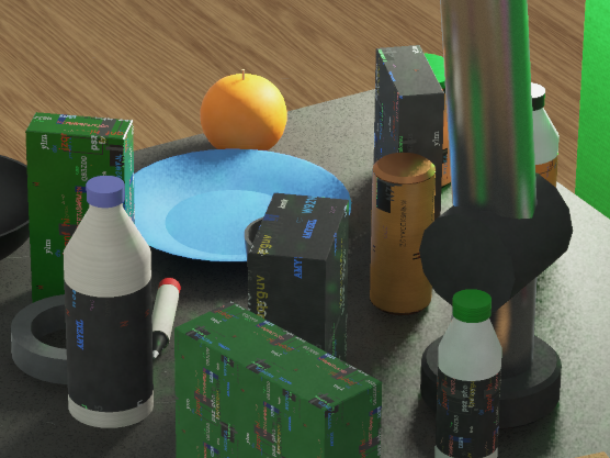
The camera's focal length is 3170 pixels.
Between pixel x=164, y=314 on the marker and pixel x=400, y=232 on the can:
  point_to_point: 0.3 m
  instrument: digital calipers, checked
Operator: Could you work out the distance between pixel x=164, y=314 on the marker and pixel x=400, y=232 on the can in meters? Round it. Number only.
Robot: 0.3
